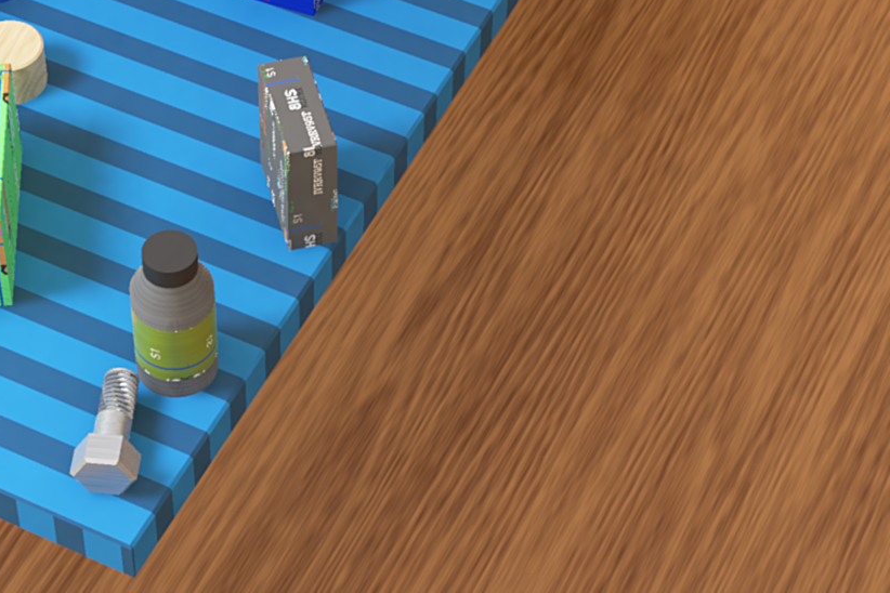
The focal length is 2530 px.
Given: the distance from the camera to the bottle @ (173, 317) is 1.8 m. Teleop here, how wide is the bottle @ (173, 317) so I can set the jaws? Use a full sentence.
The bottle @ (173, 317) has a width of 0.06 m.
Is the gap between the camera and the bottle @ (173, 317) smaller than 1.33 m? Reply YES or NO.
NO
